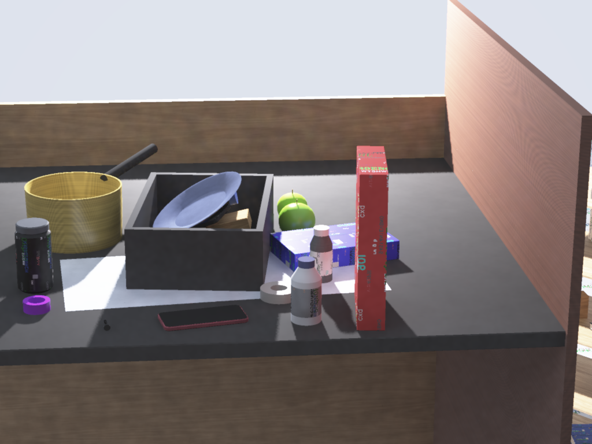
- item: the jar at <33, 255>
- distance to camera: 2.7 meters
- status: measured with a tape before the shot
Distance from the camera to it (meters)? 2.7 meters
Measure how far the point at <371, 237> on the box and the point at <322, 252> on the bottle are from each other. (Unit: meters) 0.27 meters
